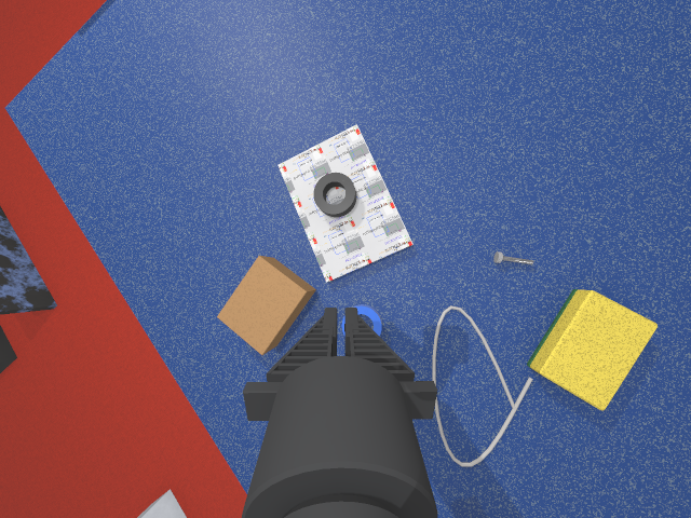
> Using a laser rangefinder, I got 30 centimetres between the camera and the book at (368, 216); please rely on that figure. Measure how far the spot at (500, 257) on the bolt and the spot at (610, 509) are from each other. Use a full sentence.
Between the spot at (500, 257) on the bolt and the spot at (610, 509), the distance is 27.8 centimetres.
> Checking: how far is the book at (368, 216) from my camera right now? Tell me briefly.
The book at (368, 216) sits 30 centimetres from the camera.
